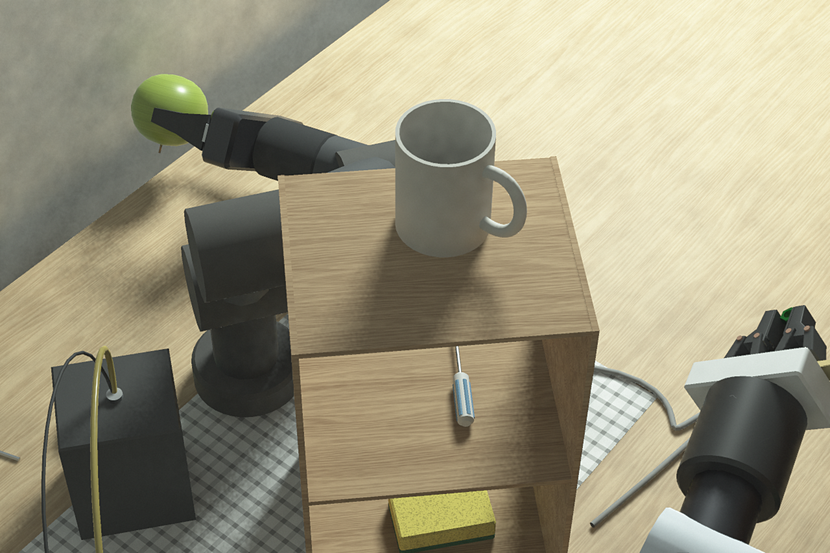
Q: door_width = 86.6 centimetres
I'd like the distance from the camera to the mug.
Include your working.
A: Actual span ≈ 8.2 cm
Edges: (395, 195), (494, 159)
Span in the image = √((494 - 395)² + (195 - 159)²) = 105 px
Focal length ≈ 1610 px
Distance from the camera = focal length × actual span / span in the image = 1610 × 8.2 / 105 = 125.7 cm
